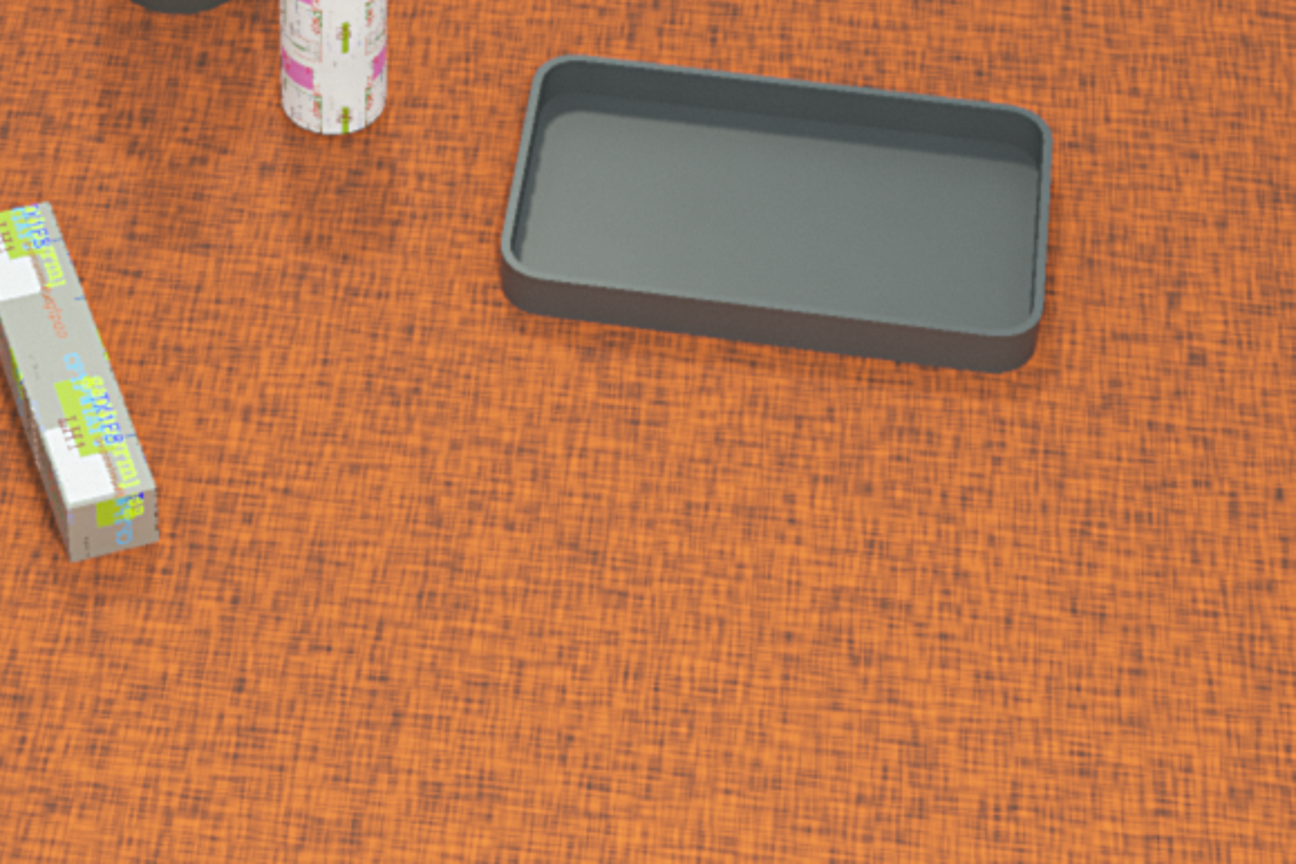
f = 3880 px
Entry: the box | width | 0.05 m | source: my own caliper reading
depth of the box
about 1.91 m

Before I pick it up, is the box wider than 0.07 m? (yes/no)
no

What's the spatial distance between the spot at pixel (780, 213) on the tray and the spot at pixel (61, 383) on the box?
about 0.4 m

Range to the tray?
about 2.03 m

